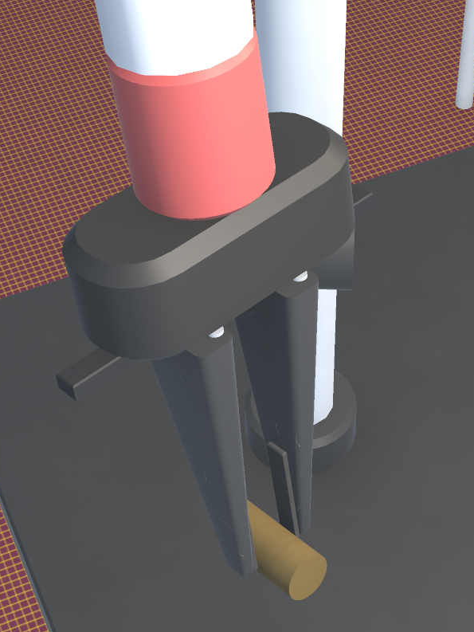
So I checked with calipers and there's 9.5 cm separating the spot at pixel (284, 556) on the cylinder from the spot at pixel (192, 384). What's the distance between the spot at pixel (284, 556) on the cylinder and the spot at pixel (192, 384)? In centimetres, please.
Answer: 9.5 cm
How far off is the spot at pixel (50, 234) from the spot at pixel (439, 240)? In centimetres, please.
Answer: roughly 135.7 cm
